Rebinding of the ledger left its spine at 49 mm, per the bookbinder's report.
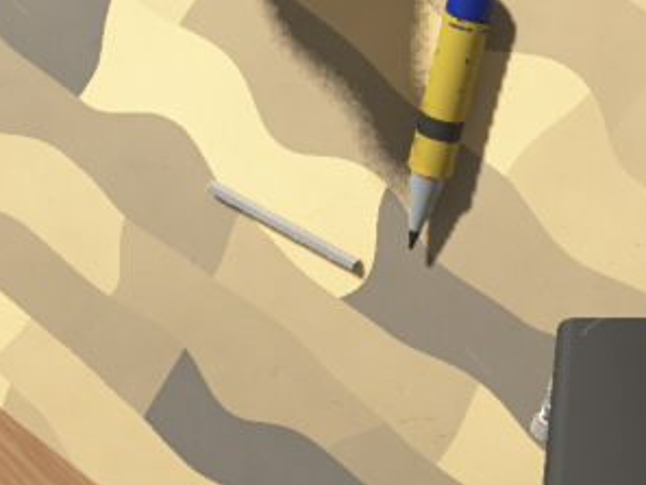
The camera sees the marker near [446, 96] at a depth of 486 mm.
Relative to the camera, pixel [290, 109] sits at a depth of 536 mm.
